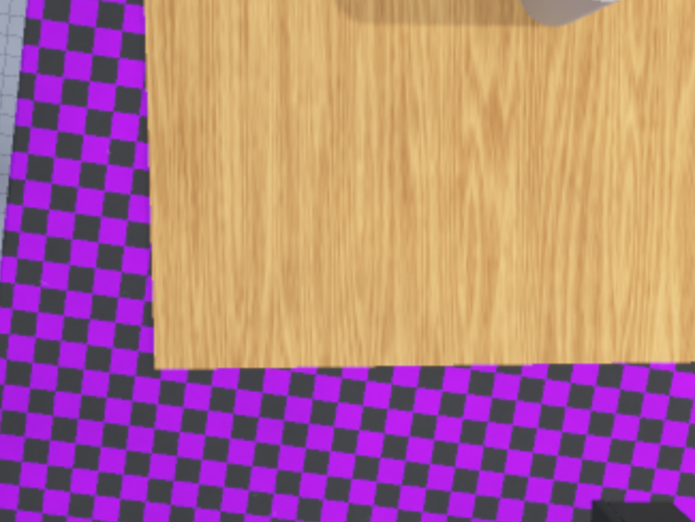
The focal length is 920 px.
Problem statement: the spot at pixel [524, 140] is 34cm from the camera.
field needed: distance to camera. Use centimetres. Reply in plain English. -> You said it's 34cm.
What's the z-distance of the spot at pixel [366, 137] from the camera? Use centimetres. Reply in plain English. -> 34cm from the camera.
